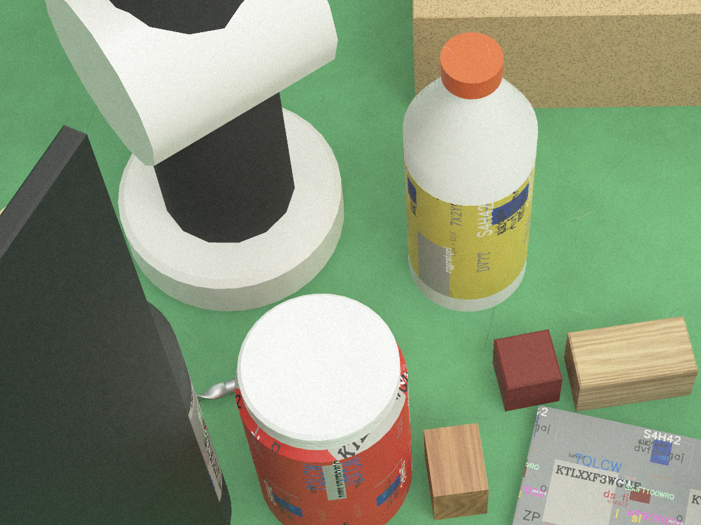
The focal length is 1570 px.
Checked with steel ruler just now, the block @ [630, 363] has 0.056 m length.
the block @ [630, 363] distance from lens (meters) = 0.692
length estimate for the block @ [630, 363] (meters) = 0.056
